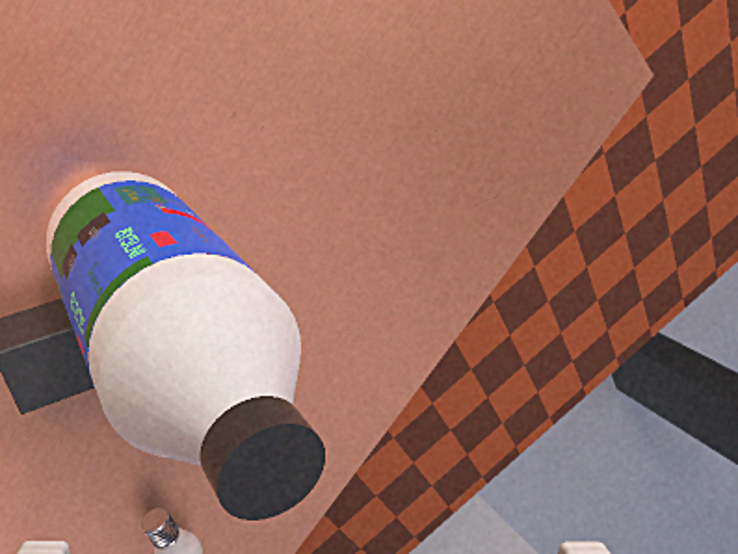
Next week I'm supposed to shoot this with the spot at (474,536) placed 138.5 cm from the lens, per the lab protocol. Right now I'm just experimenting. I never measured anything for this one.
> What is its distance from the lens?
172.2 cm
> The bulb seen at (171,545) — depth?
34.4 cm
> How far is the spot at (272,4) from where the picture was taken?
28.8 cm
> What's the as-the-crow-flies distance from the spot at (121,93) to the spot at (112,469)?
19.4 cm
